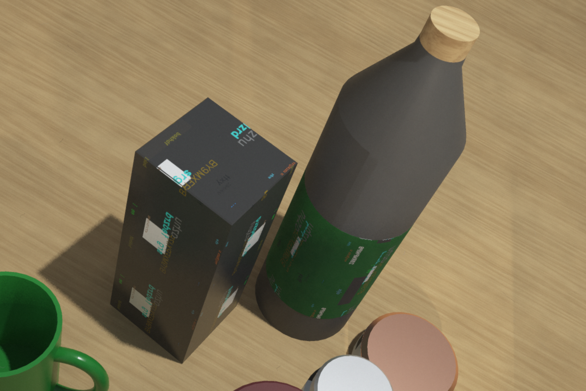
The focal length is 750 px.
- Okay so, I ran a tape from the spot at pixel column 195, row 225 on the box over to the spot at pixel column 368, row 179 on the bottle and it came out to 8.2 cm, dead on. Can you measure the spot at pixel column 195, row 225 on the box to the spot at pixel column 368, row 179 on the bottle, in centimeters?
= 8.2
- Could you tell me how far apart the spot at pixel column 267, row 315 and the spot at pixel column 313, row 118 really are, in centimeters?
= 18.4
